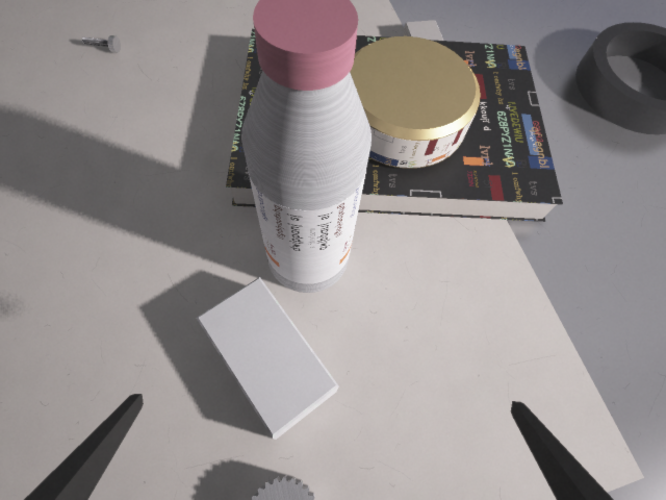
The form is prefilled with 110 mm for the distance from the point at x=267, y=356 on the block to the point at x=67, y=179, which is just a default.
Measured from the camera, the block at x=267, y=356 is 214 mm away.
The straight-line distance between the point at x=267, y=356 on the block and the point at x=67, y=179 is 188 mm.
